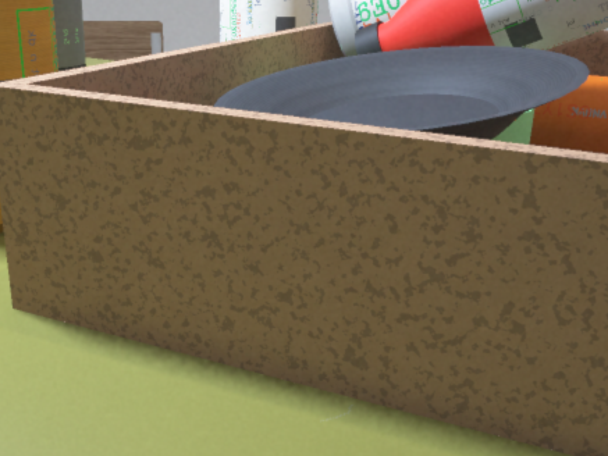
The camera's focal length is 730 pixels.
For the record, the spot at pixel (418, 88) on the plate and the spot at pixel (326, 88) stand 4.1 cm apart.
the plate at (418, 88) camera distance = 32.7 cm
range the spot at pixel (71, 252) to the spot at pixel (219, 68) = 14 cm
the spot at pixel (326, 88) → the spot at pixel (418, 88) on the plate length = 4.1 cm
